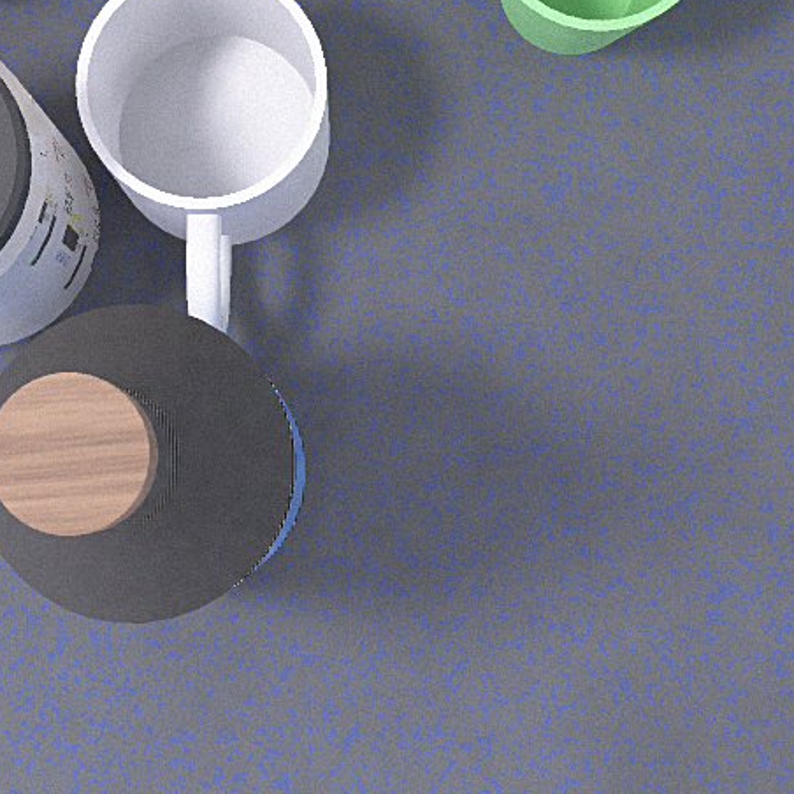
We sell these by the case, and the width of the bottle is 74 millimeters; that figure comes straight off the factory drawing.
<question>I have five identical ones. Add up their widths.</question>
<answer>370 millimeters.</answer>
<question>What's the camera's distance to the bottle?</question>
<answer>Around 386 millimeters.</answer>
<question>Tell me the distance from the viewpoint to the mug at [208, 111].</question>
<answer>Around 688 millimeters.</answer>
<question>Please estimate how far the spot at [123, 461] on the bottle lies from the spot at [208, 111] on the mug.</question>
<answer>Around 319 millimeters.</answer>
